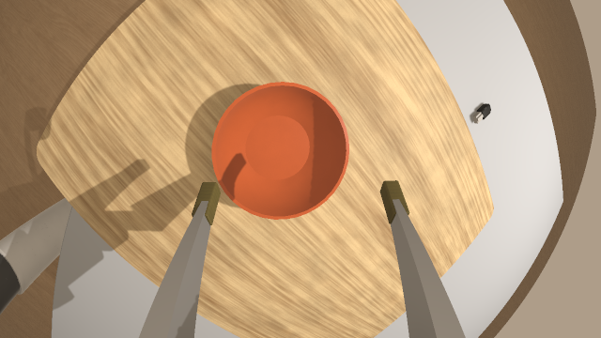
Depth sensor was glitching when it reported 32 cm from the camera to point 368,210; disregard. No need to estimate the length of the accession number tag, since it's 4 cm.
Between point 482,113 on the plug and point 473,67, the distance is 7 cm.
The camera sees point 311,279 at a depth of 27 cm.
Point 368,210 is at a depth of 27 cm.
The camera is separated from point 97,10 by 58 cm.
